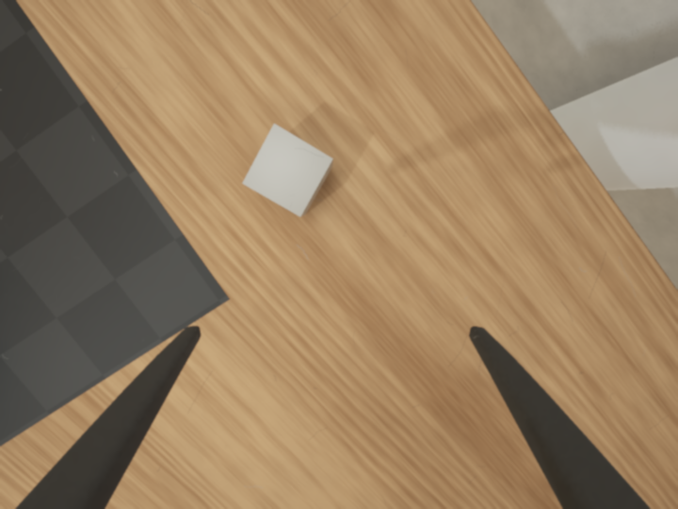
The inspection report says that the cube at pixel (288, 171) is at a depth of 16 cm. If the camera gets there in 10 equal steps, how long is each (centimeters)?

1.6cm

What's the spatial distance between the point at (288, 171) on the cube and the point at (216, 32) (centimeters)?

9cm

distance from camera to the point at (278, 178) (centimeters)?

16cm

